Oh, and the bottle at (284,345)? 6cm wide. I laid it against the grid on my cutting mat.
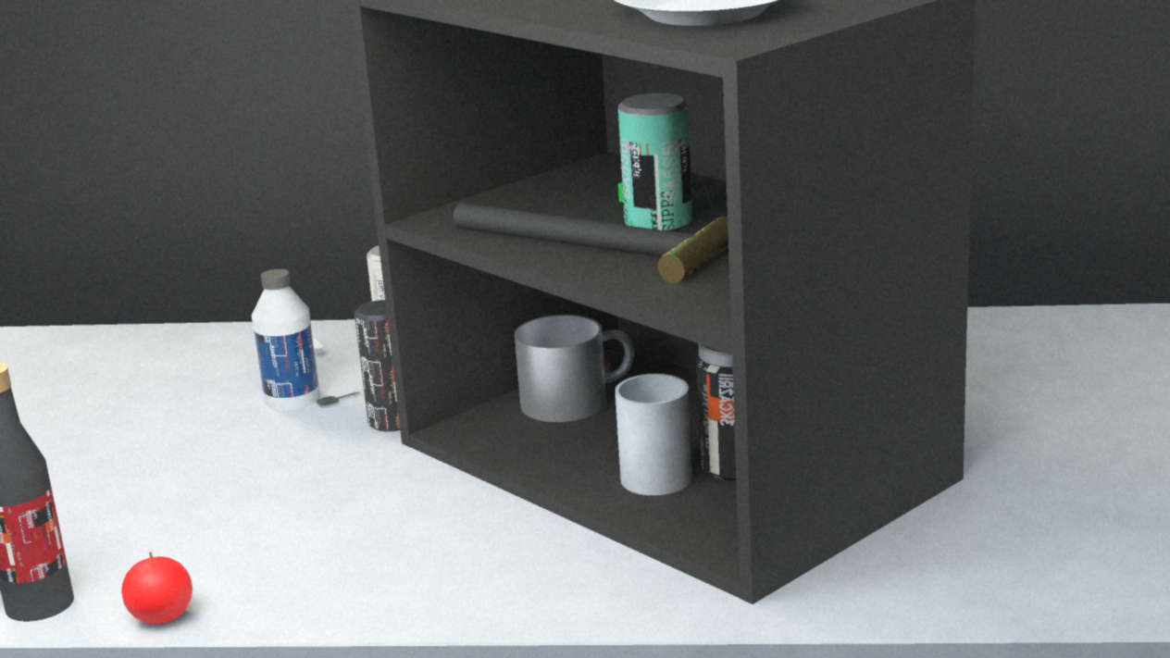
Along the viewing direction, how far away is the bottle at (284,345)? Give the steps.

Real span = 6.0 cm (as stated)
Edges: (255, 343), (312, 335)
Apparent span = sqrt((312 - 255)^2 + (343 - 335)^2) = 58 px
Focal length ≈ 1770 px
Depth = focal length * real span / apparent span = 1770 * 6.0 / 58 = 183.1 cm
